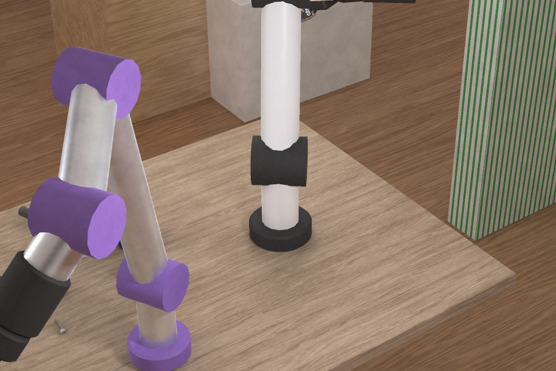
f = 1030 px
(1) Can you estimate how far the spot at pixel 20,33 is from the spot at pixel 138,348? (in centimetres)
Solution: 280.8cm
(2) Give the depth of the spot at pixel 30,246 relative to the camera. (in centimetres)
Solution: 119.3cm
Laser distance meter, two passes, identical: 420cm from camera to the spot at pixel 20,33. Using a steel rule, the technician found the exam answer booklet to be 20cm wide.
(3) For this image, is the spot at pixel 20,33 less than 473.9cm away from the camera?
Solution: yes
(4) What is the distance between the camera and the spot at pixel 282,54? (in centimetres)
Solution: 177cm
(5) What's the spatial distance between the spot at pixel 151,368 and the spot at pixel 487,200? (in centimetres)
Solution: 155cm
